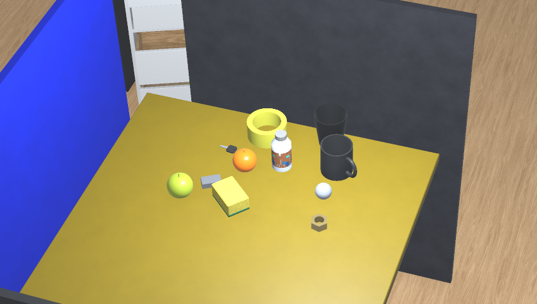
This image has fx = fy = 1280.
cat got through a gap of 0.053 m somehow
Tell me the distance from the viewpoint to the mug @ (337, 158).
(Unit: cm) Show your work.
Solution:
Actual span ≈ 11.9 cm
Opposite edges: (338, 134), (338, 180)
Apparent span = 180 − 134 = 46 px
Distance from the camera = focal length × actual span ÷ apparent span = 1280 × 11.9 ÷ 46 = 331.1 cm
